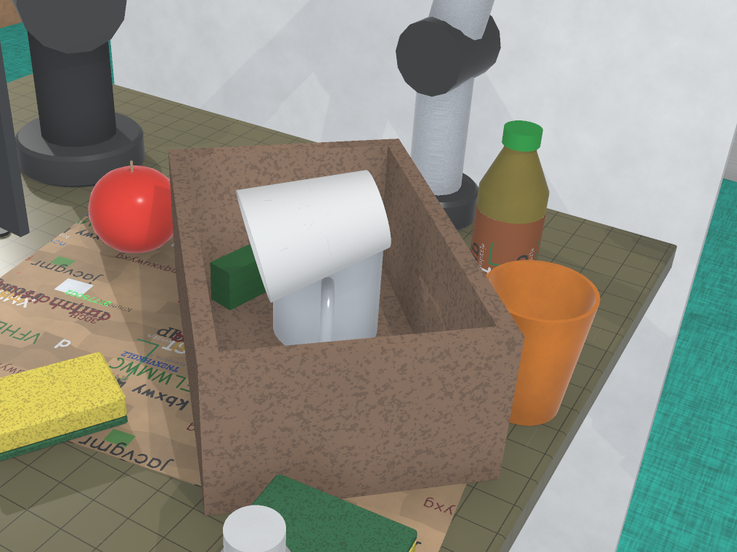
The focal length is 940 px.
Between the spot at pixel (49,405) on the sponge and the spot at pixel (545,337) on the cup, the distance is 0.344 meters.
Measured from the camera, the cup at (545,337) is 0.639 meters away.
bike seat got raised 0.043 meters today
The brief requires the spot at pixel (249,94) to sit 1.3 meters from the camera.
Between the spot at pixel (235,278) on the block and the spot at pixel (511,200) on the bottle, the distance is 0.235 meters.
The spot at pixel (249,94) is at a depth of 1.288 meters.
